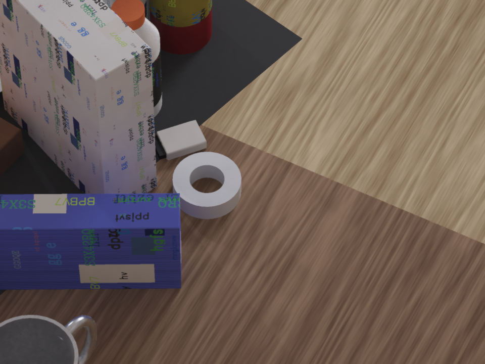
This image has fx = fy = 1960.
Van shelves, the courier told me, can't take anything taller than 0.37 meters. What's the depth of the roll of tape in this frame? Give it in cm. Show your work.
Physical size ~ 6.2 cm
Edges: (173, 185), (241, 185)
Size in the image = 241 - 173 = 68 px
Depth = focal length * physical size / size in the image = 1960 * 6.2 / 68 = 178.7 cm
